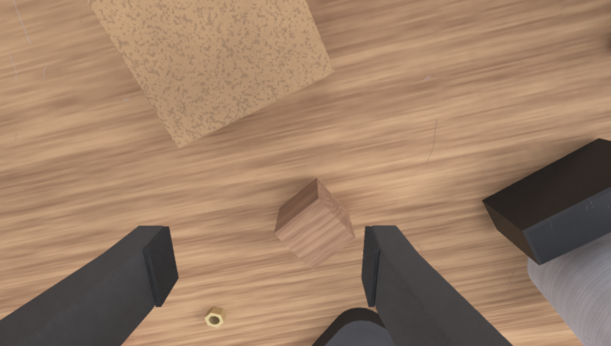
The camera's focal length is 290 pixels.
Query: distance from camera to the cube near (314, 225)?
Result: ~163 mm
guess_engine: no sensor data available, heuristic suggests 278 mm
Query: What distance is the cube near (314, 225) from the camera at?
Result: ~163 mm
